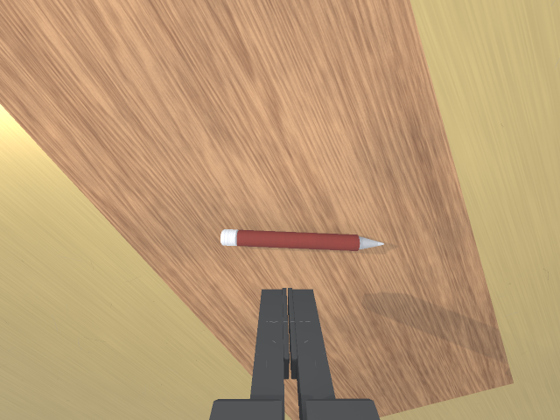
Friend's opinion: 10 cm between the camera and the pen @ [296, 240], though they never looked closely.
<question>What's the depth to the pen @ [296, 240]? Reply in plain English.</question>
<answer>It's roughly 13.3 cm from the lens.</answer>
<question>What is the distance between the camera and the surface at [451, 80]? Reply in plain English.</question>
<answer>Its depth is about 10.8 cm.</answer>
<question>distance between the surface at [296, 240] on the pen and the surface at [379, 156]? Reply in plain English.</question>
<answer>It's about 7.1 cm.</answer>
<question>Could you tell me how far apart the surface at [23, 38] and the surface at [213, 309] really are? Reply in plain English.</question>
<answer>Around 19.7 cm.</answer>
